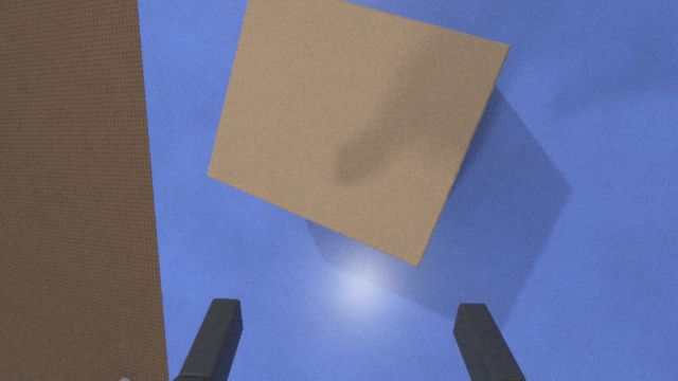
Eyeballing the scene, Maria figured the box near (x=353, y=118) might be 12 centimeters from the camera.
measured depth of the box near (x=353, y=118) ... 16 centimeters
